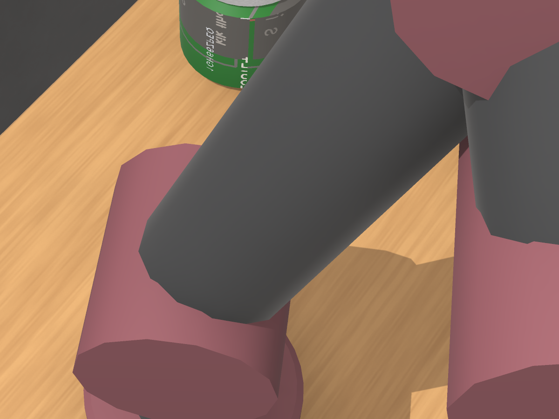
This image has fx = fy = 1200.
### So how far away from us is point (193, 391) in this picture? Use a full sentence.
Point (193, 391) sits 0.543 meters from the camera.

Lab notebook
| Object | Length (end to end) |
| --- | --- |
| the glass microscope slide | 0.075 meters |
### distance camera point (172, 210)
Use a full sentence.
The range from the camera to point (172, 210) is 0.493 meters.

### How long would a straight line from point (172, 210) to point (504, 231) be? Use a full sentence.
The 3D distance between point (172, 210) and point (504, 231) comes to 0.177 meters.

